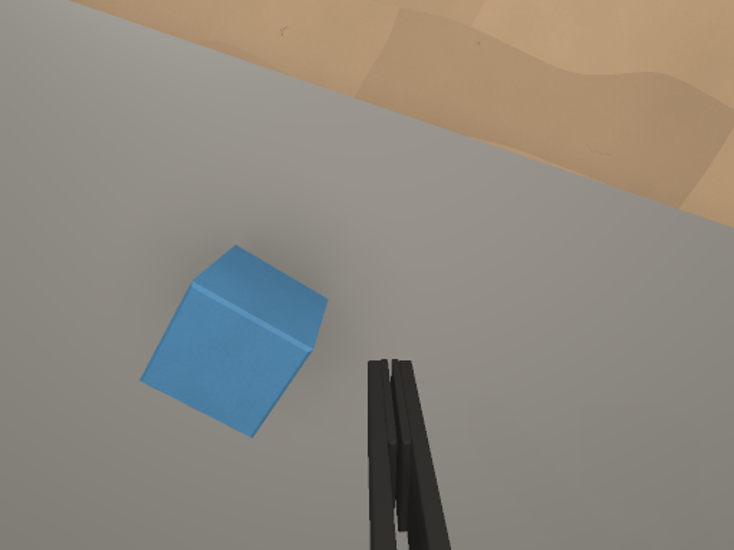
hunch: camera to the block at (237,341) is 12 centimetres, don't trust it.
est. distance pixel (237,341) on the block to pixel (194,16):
10.7 centimetres.
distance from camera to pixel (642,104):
13.9 centimetres.
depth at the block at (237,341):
12.4 centimetres.
